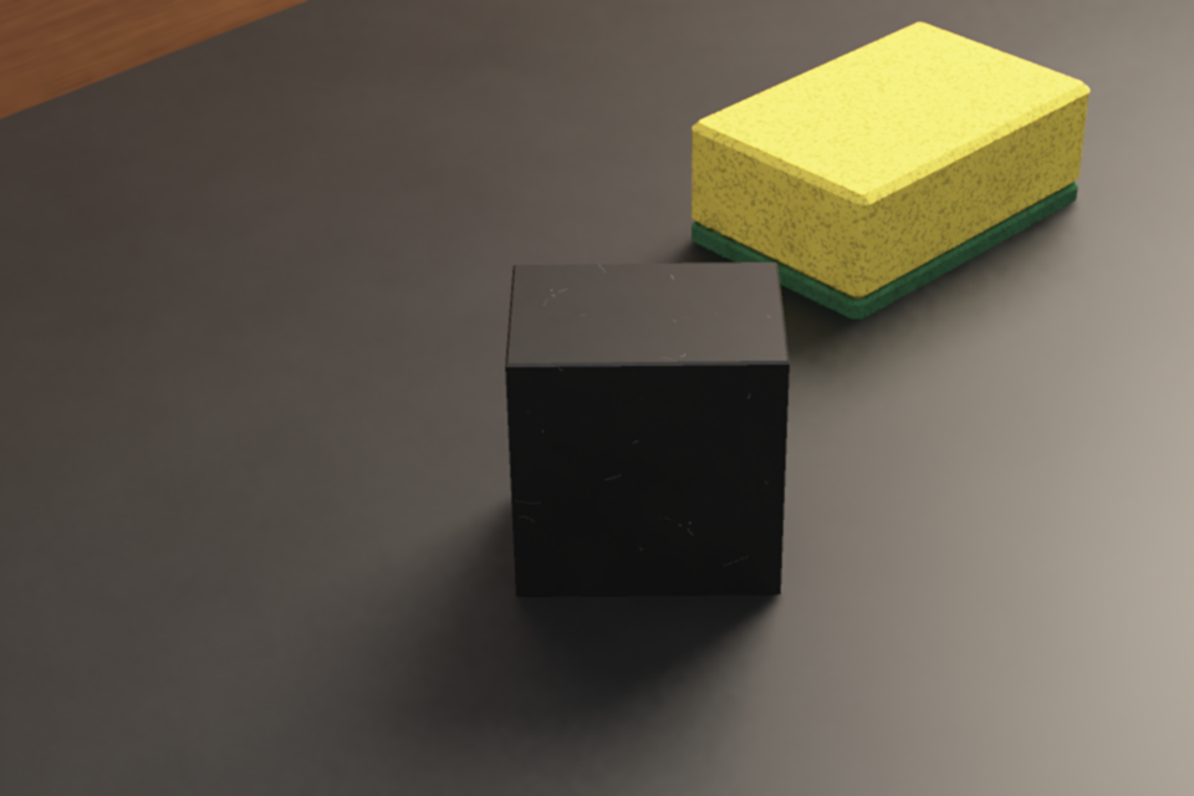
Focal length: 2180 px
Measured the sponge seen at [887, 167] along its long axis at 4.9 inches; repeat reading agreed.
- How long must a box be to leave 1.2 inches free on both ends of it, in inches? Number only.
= 7.3
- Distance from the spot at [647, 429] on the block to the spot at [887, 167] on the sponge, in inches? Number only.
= 6.4
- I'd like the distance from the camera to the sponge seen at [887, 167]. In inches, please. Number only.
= 24.7
